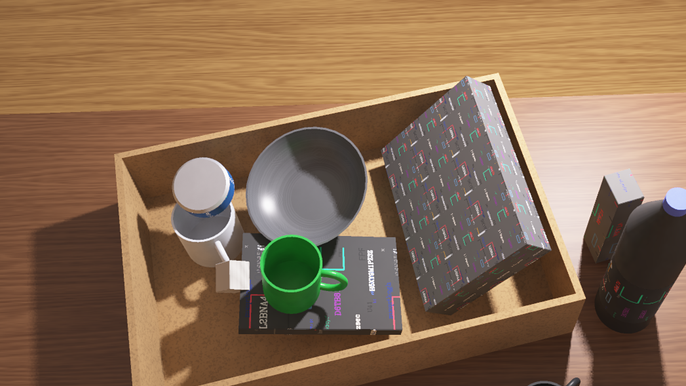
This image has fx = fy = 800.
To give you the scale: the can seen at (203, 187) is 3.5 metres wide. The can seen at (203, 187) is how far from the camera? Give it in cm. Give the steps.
3.5 metres can't be right, so I'll go by the picture.
True size ≈ 9.0 cm
Edge pixels: (181, 166), (224, 209)
Apparent size = √((224 − 181)² + (209 − 166)²) = 61 px
Distance from the camera = focal length × true size / apparent size = 800 × 9.0 / 61 = 118.0 cm
